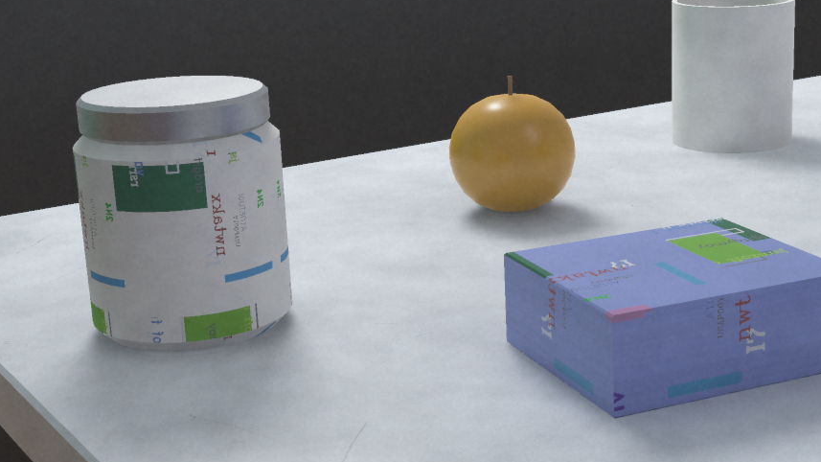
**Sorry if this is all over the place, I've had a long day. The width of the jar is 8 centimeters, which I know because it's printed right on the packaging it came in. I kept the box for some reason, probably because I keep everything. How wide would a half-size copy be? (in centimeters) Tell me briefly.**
Going by the figure you gave, it's 4 cm.

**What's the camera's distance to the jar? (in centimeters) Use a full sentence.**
The range from the camera to the jar is 54.5 cm.

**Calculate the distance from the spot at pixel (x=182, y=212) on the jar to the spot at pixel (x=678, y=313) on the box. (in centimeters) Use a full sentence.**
As the crow flies, the spot at pixel (x=182, y=212) on the jar to the spot at pixel (x=678, y=313) on the box is 19.5 cm.

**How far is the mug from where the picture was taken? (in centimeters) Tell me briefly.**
The camera is separated from the mug by 85.6 cm.

